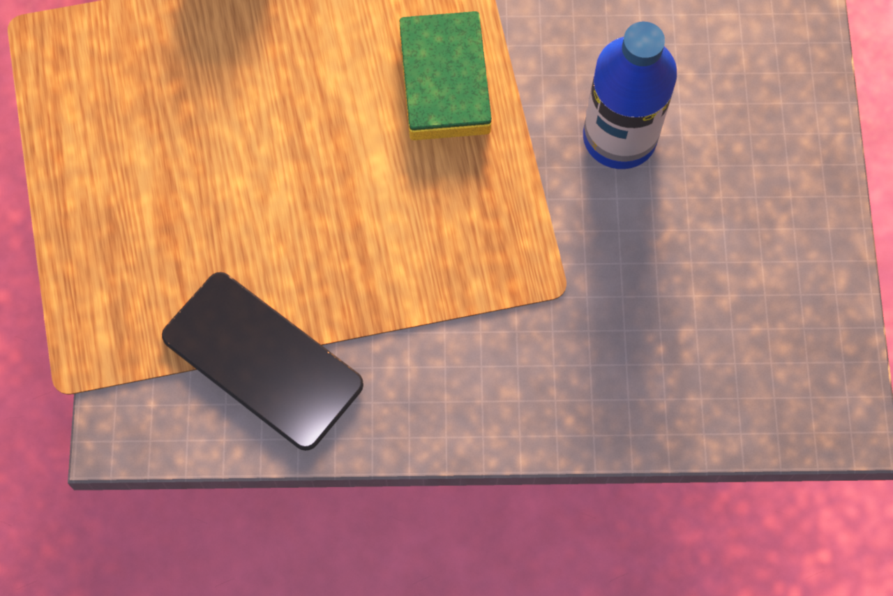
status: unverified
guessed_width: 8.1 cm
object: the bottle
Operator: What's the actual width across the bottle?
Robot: 5.9 cm
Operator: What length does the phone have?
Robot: 15.2 cm
